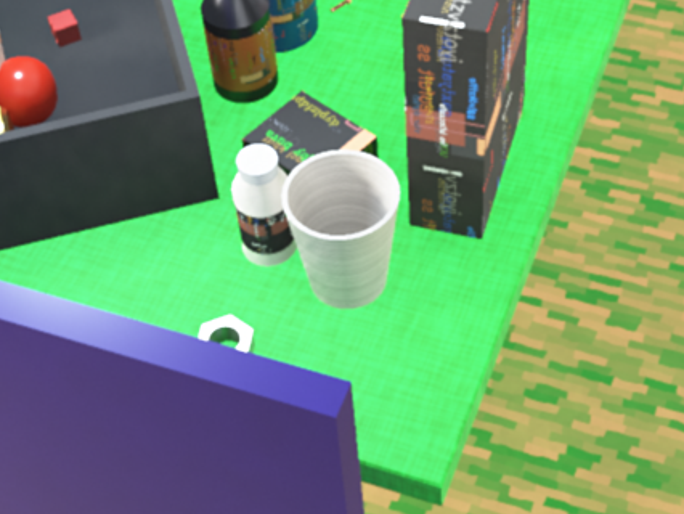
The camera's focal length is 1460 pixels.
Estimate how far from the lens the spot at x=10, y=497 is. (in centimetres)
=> 85.9 centimetres
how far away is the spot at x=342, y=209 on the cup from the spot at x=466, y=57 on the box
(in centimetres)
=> 17.9 centimetres
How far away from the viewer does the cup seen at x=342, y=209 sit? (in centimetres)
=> 112.6 centimetres
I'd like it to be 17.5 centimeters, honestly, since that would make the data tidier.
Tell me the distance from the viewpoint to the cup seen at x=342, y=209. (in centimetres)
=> 112.6 centimetres
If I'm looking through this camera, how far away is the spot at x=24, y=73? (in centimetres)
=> 121.7 centimetres
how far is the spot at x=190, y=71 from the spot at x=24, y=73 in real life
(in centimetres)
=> 17.6 centimetres
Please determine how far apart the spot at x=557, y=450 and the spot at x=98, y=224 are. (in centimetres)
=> 84 centimetres
